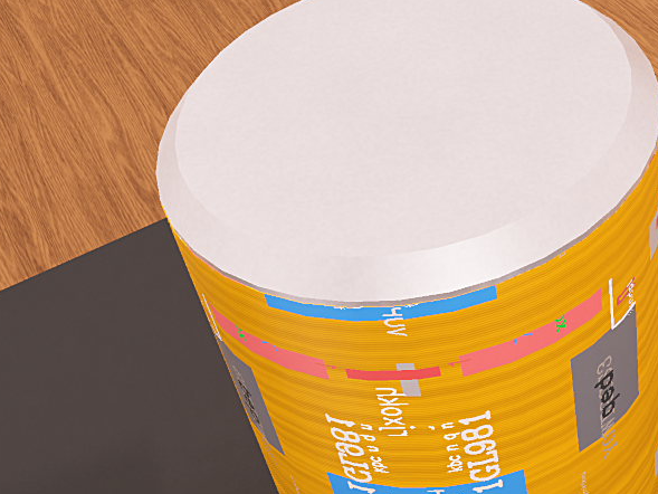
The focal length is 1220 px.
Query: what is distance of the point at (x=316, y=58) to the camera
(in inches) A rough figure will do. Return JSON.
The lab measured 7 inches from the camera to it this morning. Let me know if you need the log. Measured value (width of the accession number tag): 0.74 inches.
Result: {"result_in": 7}
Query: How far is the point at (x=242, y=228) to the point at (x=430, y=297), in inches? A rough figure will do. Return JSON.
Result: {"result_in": 1}
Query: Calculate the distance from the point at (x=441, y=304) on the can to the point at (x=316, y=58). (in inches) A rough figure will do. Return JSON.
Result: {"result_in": 2}
